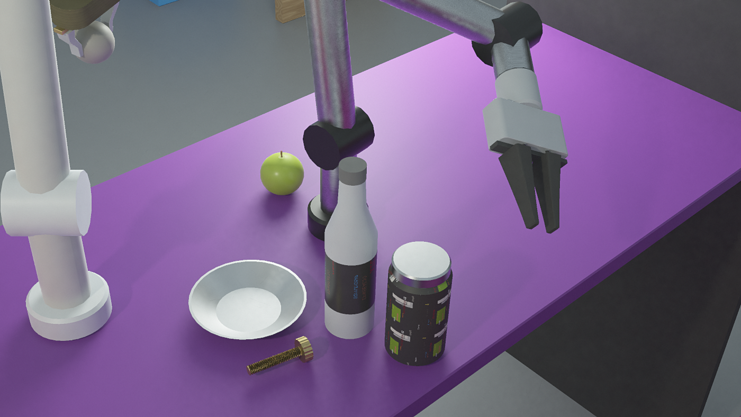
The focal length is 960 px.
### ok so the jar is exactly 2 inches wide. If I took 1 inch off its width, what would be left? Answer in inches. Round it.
That comes to 1 inch.

